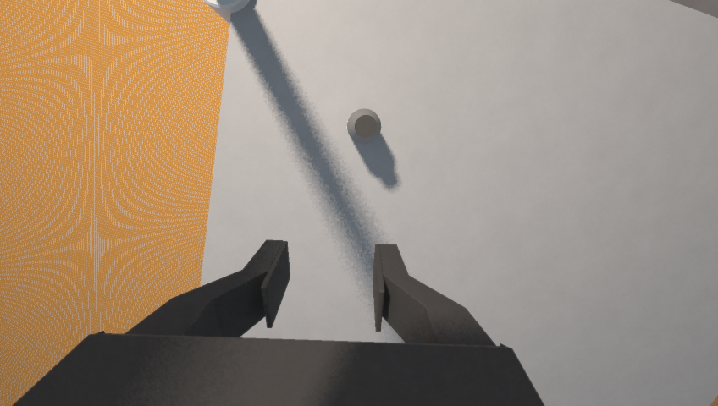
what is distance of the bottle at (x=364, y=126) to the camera 36.5 cm
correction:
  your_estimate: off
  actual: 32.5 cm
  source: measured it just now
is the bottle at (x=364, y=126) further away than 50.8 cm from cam no
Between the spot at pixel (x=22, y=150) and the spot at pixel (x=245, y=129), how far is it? 129.9 cm
